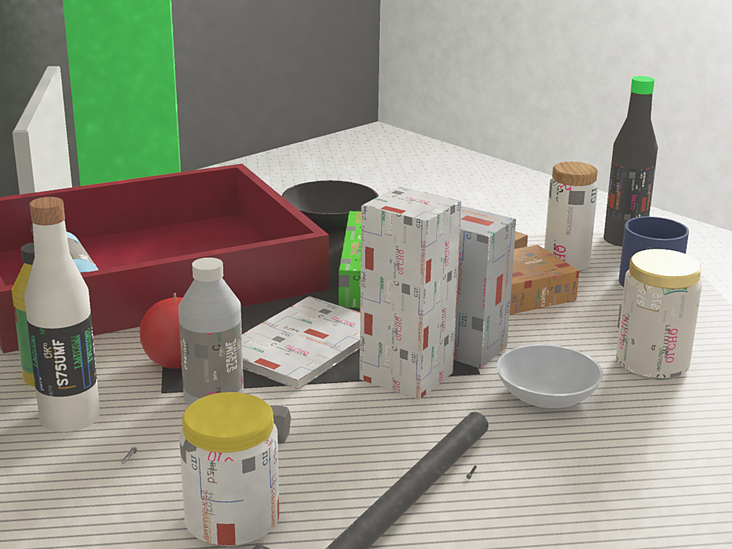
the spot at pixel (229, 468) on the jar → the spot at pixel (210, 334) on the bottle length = 22.6 centimeters
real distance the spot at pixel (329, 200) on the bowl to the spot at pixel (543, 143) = 286.5 centimeters
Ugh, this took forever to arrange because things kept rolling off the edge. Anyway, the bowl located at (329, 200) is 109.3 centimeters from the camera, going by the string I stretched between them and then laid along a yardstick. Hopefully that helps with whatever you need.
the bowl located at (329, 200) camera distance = 109.3 centimeters
